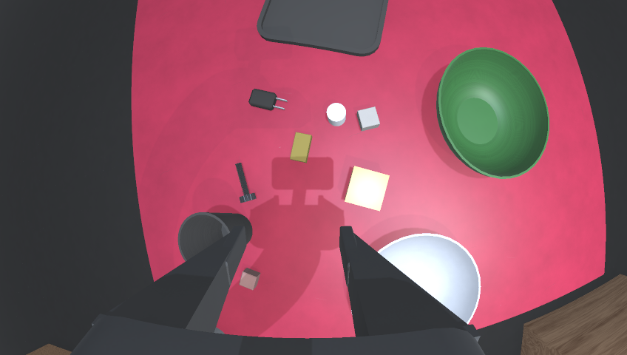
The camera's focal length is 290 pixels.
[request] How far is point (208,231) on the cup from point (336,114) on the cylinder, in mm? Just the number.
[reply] 241
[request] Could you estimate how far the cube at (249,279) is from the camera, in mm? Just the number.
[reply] 396
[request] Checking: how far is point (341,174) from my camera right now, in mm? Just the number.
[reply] 410
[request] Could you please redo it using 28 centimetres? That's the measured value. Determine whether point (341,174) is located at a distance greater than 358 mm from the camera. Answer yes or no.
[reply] No.
